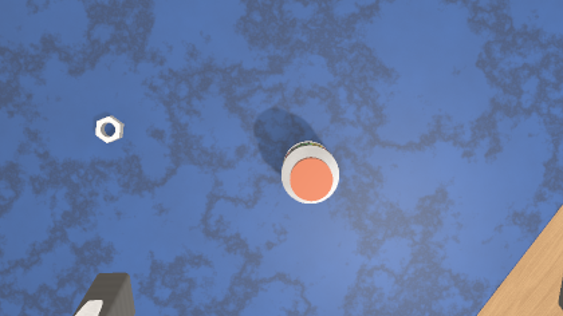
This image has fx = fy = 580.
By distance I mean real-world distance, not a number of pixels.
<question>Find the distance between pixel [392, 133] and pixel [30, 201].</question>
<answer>31.3 cm</answer>
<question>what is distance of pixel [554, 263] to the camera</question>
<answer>115.9 cm</answer>
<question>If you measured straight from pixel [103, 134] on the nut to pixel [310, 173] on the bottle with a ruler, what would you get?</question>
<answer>19.1 cm</answer>
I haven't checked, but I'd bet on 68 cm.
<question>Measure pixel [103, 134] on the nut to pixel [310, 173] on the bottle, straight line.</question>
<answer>19.1 cm</answer>
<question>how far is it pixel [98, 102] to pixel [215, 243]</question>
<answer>15.3 cm</answer>
